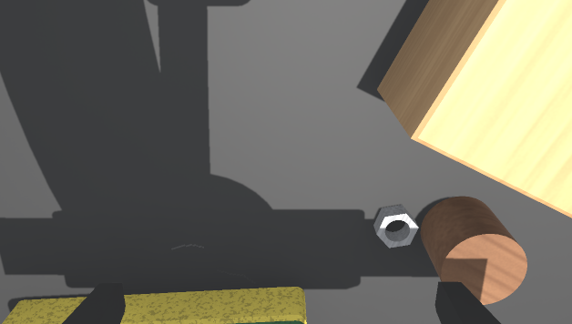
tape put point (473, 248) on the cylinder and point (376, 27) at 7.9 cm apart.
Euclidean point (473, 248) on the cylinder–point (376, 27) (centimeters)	7.9
